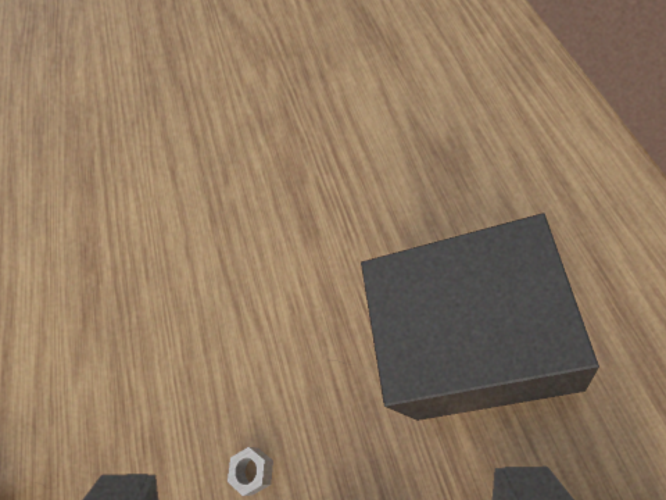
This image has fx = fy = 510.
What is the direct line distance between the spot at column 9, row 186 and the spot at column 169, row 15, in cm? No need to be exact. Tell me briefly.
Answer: Around 20 cm.
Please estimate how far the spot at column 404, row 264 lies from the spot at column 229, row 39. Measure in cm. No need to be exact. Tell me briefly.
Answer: About 28 cm.
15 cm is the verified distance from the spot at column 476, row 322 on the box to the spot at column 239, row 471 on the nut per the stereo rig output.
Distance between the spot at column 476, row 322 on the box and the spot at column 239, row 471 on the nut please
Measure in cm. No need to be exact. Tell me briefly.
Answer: 15 cm, going by the figure you gave.
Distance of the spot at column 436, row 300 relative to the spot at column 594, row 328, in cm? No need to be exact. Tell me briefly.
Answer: It comes to 9 cm.
